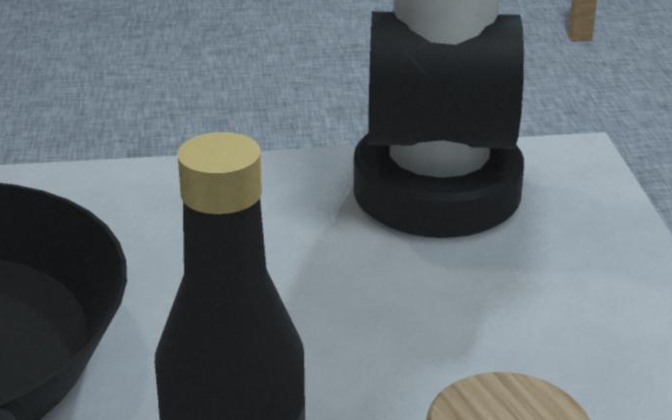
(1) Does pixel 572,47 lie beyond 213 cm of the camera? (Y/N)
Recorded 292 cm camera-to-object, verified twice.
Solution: Y
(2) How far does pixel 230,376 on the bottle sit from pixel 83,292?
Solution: I get 30 cm.
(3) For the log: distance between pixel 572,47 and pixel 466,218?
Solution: It comes to 222 cm.
